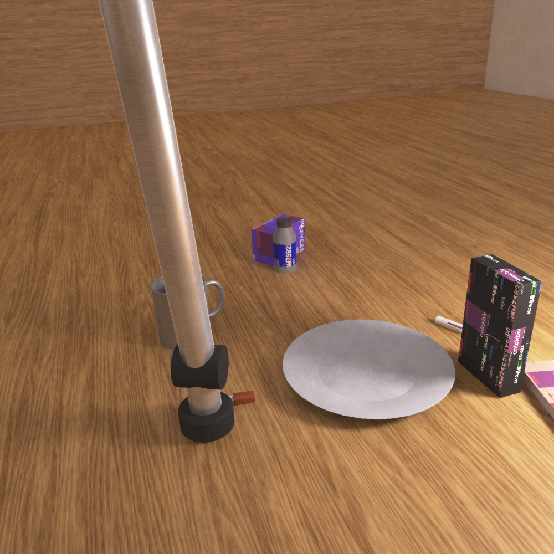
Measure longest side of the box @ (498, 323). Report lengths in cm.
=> It comes to about 18.1 cm.
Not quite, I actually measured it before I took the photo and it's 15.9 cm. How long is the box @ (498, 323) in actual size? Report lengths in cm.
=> 15.9 cm.
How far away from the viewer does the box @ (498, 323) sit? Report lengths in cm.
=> Depth: 63 cm.
